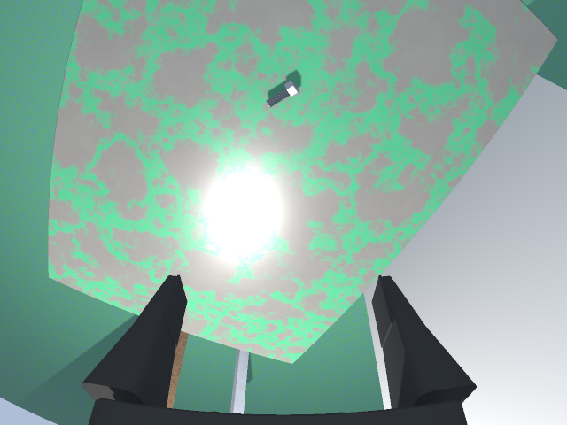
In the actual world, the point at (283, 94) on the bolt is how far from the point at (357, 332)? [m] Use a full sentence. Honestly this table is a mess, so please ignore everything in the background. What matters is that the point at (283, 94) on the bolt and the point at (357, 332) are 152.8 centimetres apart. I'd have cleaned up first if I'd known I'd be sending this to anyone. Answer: The direct distance between the point at (283, 94) on the bolt and the point at (357, 332) works out to 1.528 m.
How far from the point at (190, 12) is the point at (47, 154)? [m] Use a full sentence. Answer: The Euclidean distance from the point at (47, 154) to the point at (190, 12) measures 1.109 m.
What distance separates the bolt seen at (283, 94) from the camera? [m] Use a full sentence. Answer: The bolt seen at (283, 94) has a depth from the camera of 0.37 m.
